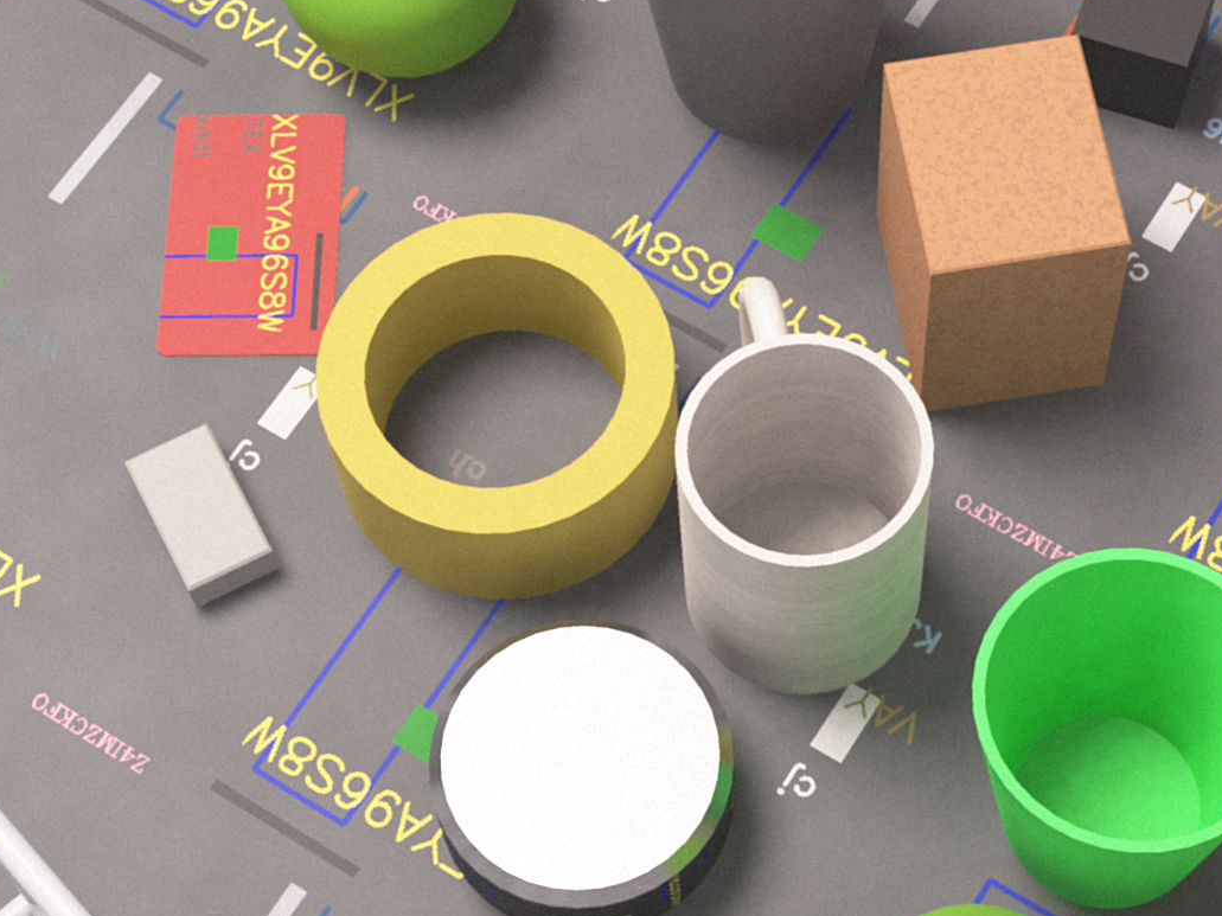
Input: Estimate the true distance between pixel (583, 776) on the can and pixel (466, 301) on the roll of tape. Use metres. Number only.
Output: 0.161
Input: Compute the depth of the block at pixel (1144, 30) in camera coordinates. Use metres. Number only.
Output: 0.975
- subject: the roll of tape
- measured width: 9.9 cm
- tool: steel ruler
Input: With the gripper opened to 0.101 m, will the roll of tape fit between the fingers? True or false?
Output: true
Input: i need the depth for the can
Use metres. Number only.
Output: 0.853
